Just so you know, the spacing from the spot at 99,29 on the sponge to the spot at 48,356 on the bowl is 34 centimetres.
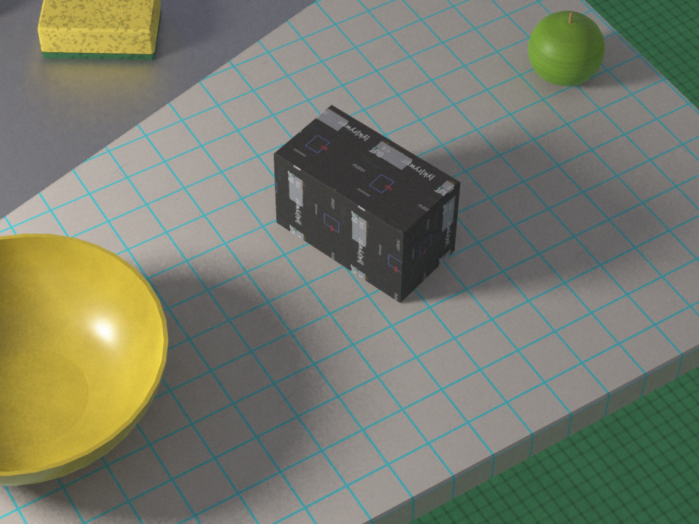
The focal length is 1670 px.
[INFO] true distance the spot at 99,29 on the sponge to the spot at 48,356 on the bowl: 34 centimetres
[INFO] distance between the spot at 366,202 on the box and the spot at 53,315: 26.2 centimetres
